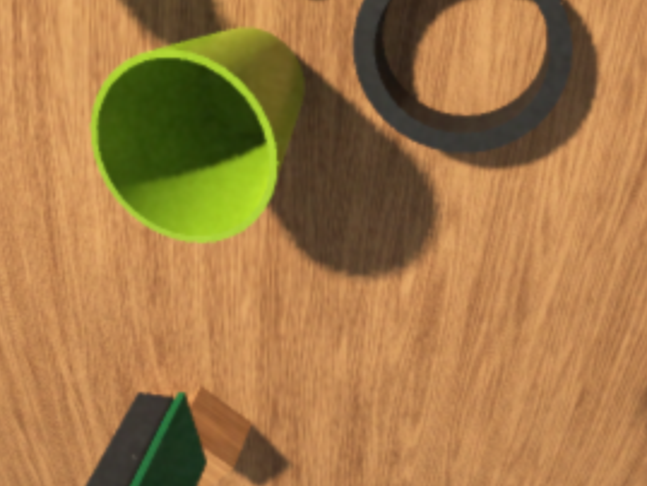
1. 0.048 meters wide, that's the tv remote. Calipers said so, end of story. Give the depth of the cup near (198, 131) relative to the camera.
The camera is 0.336 meters from the cup near (198, 131).
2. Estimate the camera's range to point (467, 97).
That's 0.317 meters.
